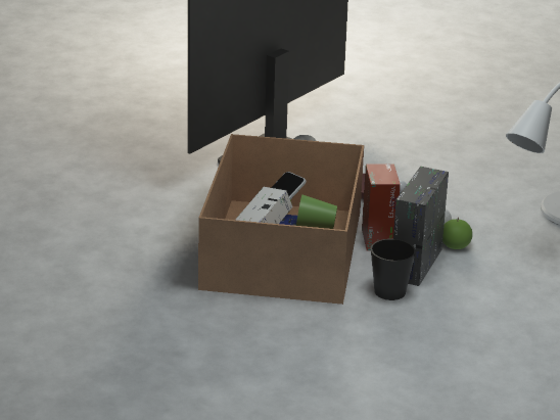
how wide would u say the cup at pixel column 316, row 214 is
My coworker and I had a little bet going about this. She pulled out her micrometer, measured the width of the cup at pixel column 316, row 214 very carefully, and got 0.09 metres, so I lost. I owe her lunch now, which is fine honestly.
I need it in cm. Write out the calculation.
Real size ≈ 9.0 cm (given)
No estimate is needed, so the answer is 9.0 cm.
